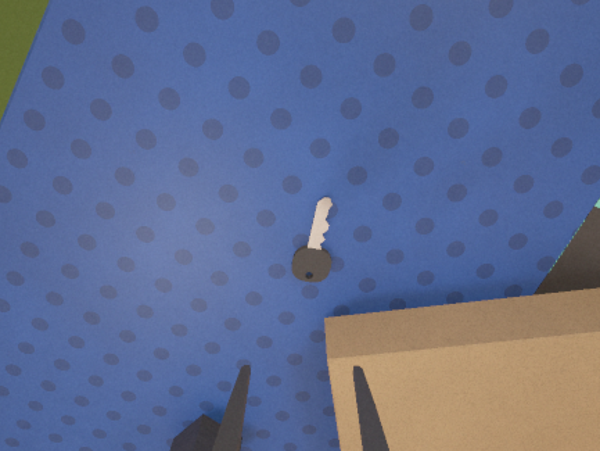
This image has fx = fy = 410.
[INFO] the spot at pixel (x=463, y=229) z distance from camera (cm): 20
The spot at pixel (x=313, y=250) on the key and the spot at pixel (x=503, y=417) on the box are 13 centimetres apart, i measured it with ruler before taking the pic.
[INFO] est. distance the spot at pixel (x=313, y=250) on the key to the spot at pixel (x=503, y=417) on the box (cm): 13
